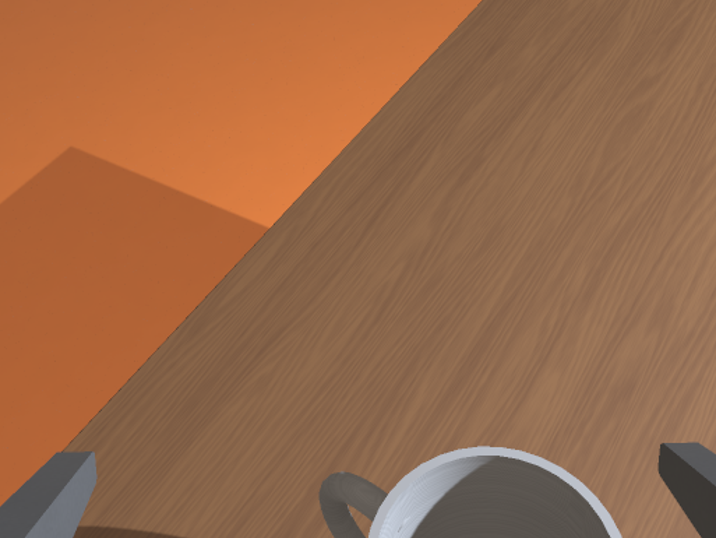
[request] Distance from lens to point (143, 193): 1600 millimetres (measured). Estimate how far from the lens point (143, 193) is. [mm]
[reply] It's 1600 millimetres.
